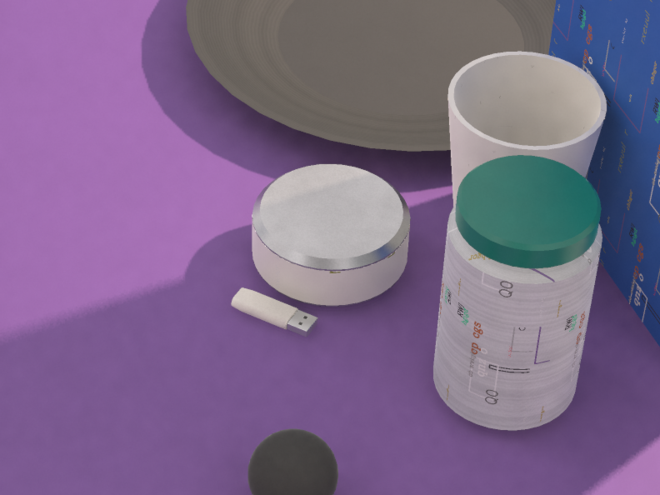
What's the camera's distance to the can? 961 mm
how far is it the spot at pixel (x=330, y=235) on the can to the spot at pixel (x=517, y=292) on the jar 153 mm
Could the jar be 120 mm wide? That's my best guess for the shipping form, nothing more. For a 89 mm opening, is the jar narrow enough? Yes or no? yes
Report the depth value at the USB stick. 956 mm
